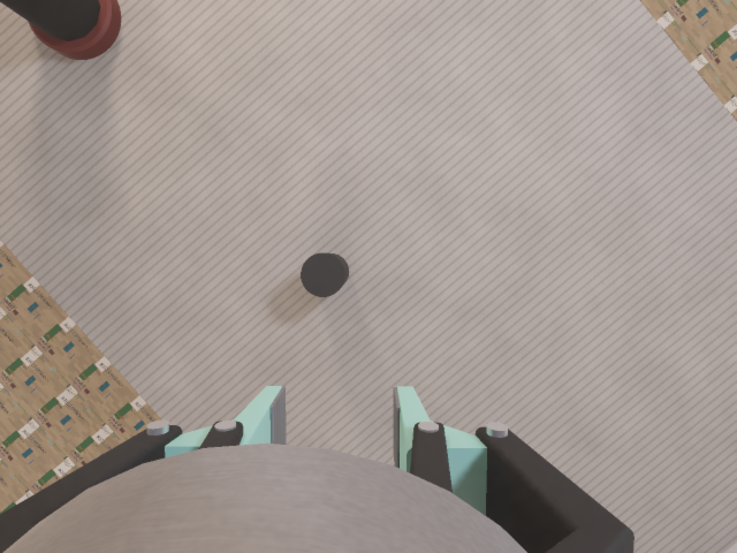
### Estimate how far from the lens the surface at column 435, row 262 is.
47.1 cm

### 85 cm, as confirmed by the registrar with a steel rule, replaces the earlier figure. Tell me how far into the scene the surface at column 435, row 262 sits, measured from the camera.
85 cm

